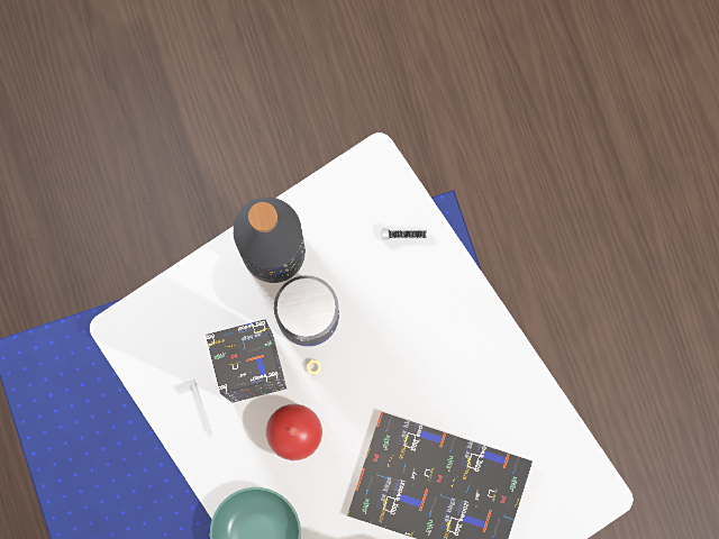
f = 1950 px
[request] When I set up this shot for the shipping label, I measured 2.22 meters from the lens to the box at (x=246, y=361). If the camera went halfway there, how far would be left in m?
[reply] 1.11
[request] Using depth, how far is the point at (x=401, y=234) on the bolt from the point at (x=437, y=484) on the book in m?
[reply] 0.32
